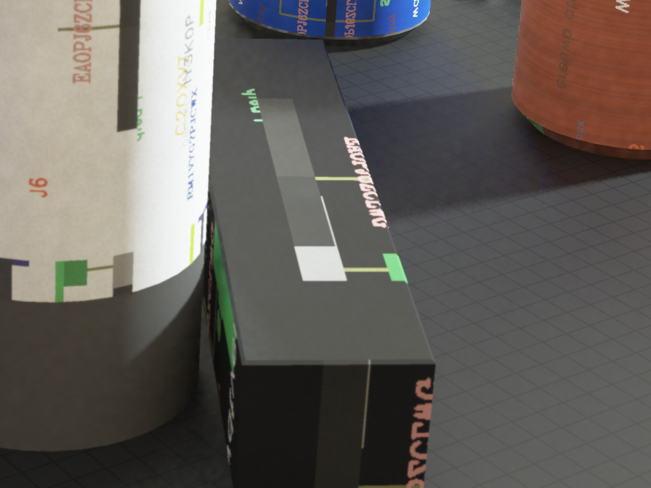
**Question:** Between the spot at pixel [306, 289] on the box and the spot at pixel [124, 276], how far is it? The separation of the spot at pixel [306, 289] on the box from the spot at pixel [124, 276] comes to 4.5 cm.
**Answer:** 4.5 cm.

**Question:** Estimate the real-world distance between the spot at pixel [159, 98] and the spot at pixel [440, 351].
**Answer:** 12.3 cm.

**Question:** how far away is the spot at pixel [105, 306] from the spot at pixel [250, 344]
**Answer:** 3.6 cm.

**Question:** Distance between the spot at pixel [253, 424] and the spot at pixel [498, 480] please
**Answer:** 6.3 cm.

